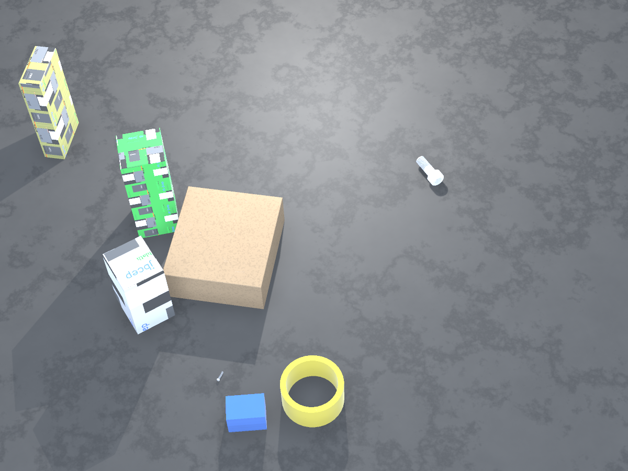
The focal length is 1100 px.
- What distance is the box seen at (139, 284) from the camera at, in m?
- ~1.62 metres
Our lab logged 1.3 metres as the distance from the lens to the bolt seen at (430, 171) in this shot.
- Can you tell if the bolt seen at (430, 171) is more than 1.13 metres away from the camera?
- yes
